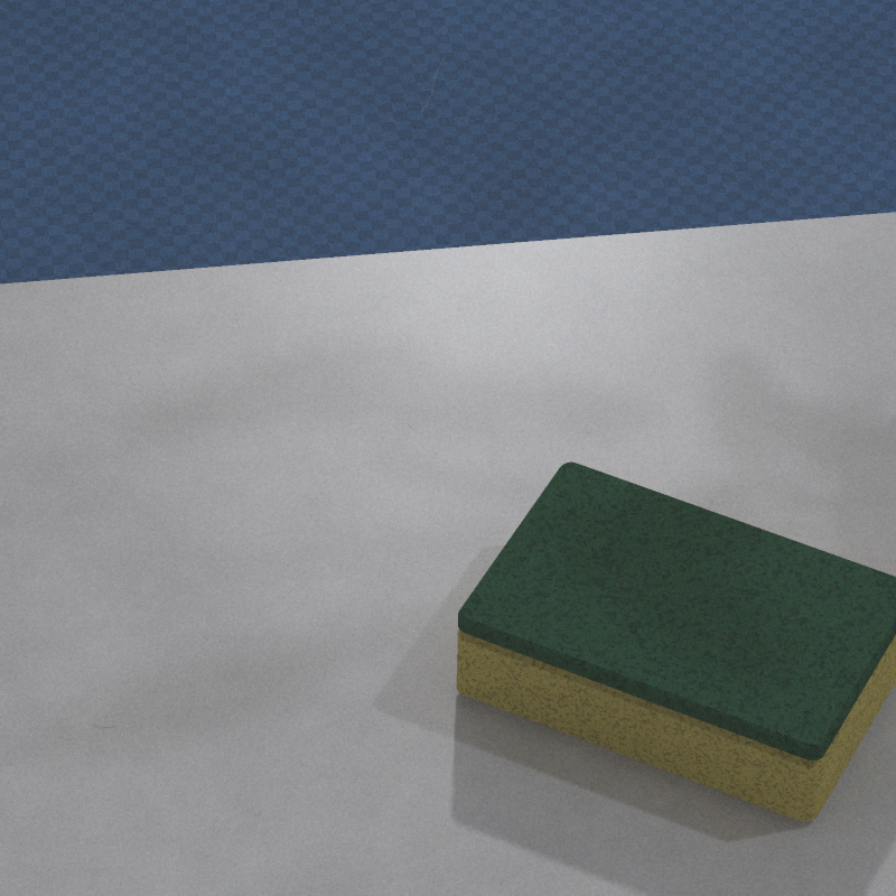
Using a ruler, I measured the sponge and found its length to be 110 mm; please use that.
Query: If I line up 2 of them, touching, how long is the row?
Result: 220 mm
